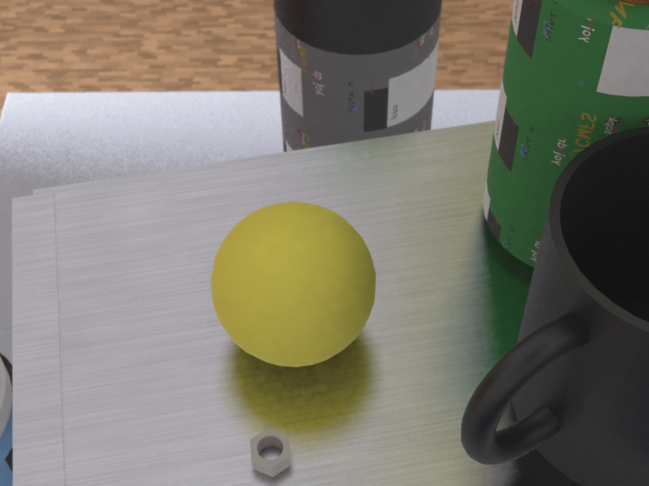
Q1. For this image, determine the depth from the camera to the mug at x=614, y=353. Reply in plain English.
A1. I'd estimate 28.3 cm.

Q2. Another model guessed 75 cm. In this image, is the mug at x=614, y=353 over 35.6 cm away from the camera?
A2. No.

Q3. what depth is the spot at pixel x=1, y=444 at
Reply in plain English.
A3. Somewhere near 42.2 cm.

